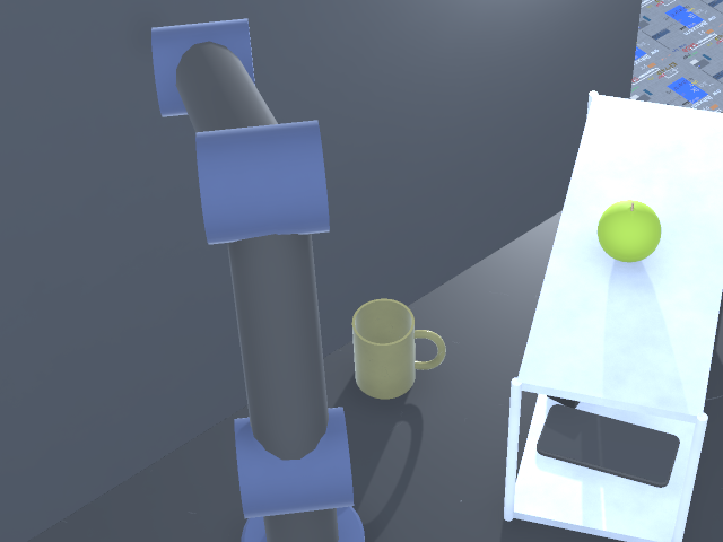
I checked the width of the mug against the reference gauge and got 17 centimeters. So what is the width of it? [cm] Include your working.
True size ≈ 17.0 cm (your figure)
No estimate is needed, so the answer is 17.0 cm.
